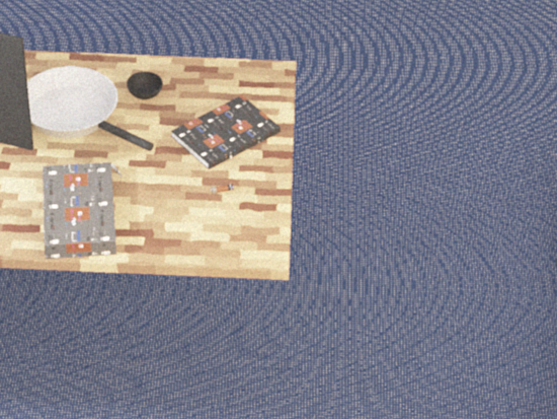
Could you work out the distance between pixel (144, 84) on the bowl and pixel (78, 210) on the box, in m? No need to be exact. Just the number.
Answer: 0.5
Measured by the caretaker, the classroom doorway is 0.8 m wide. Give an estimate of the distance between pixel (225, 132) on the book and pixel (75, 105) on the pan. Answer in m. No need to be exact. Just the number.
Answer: 0.4
